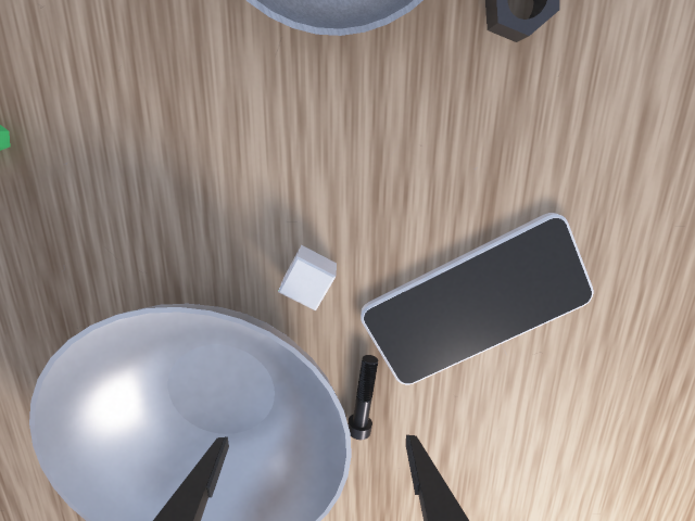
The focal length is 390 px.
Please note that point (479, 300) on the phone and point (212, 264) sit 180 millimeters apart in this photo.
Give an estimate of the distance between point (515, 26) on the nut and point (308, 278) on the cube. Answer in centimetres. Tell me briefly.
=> Straight line: 17.5 cm.
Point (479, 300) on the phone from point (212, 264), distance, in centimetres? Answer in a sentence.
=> No need to estimate: it's 18 cm.
